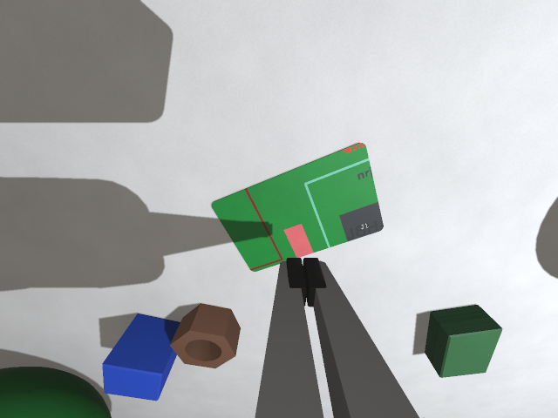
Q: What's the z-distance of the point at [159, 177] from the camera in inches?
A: 4.1 in
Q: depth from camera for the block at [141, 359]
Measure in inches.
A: 5 in
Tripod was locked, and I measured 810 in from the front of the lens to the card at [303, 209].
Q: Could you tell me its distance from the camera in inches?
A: 810 in can't be right. It looks like about 4.4 in.
